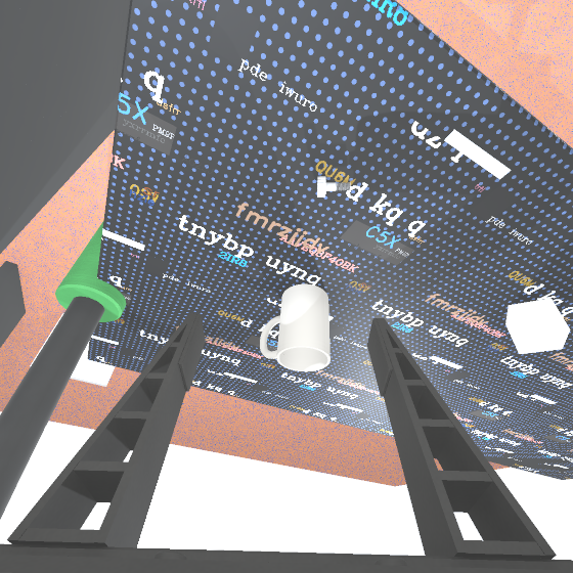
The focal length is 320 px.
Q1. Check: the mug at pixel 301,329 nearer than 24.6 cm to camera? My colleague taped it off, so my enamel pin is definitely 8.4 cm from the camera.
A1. Nope.

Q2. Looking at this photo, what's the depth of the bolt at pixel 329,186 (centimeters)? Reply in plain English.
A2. That's 30.4 cm.

